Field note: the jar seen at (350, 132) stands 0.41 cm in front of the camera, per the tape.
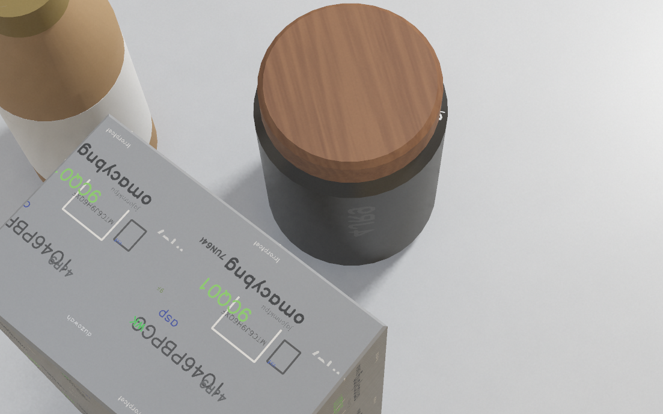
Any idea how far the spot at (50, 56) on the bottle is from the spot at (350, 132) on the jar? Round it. It's about 0.1 meters.
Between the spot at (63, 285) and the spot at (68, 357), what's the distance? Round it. 0.02 meters
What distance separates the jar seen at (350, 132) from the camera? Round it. Roughly 0.41 meters. The 0.41 cm figure must have the wrong number or unit.
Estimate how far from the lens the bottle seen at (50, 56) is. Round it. The depth is 0.41 meters.
